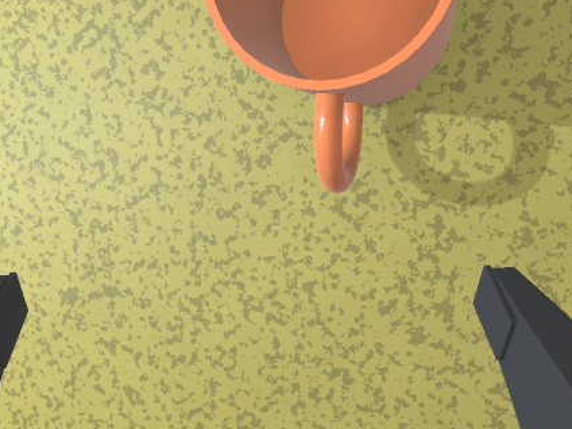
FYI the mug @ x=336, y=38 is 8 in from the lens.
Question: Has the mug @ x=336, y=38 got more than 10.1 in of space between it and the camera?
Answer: no

